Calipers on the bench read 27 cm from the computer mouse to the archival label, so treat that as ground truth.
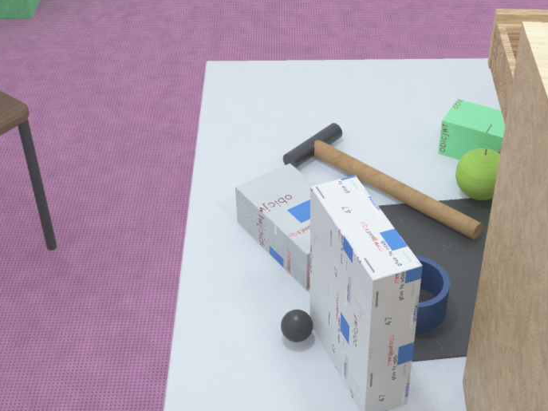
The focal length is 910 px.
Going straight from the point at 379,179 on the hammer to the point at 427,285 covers 21.2 cm.
